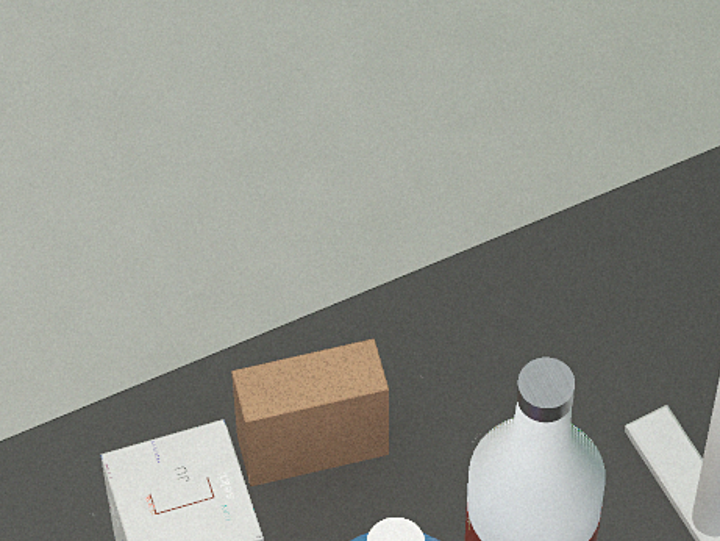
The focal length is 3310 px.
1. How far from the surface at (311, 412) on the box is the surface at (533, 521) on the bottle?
0.7 feet
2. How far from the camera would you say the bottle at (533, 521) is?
5.9 feet
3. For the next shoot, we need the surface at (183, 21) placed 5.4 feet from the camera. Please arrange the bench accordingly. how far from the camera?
9.8 feet
